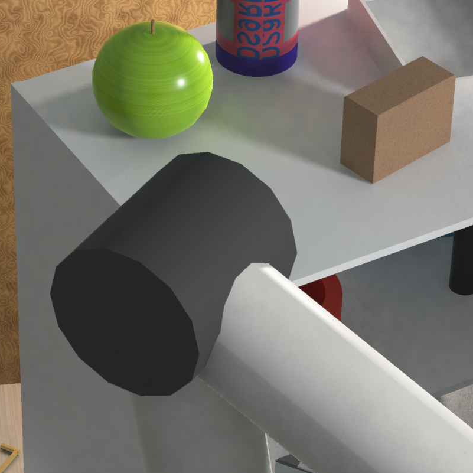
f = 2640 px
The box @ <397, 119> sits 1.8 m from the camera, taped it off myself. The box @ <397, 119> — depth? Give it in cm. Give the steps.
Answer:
Distance = 180.0 cm (your figure)
So the depth is 180.0 cm.
